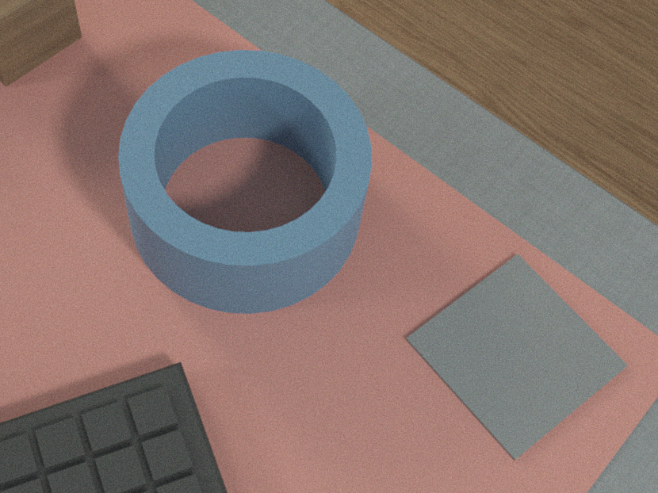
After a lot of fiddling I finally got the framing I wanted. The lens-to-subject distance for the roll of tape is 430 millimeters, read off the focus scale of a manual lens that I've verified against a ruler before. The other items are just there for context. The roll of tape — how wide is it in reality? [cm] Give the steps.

Depth ≈ 43.0 cm, as given
Edge pixels: (118, 156), (363, 205)
Span in the image = √((363 − 118)² + (205 − 156)²) = 250 px
Focal length ≈ 1040 px
Physical span = depth × span in the image ÷ focal length = 43.0 × 250 ÷ 1040 = 10.3 cm
